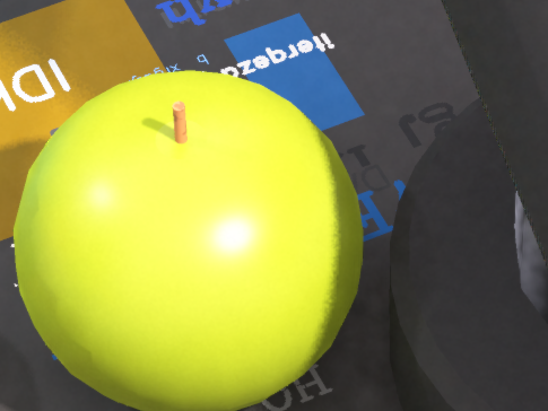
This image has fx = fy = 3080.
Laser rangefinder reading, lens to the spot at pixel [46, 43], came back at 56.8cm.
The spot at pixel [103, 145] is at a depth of 48.5cm.
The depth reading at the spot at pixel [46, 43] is 56.8cm.
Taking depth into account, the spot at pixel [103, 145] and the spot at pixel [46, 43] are 8.6cm apart.
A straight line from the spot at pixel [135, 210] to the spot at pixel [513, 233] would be 6.5cm long.
